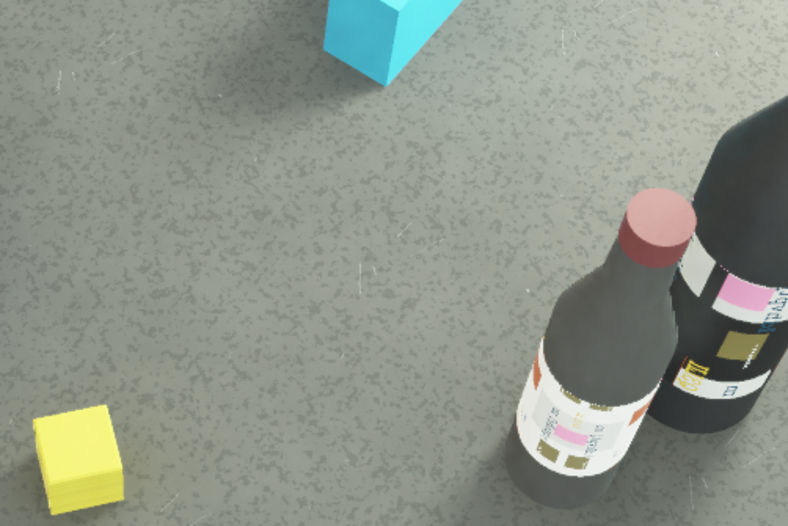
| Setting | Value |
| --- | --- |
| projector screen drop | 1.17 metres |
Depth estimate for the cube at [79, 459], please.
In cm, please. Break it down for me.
Real size ≈ 3.8 cm
Edges: (42, 467), (117, 451)
Size in pixels = √((117 - 42)² + (467 - 451)²) = 77 px
Focal length ≈ 1870 px
Depth = focal length × real size / size in pixels = 1870 × 3.8 / 77 = 92.3 cm
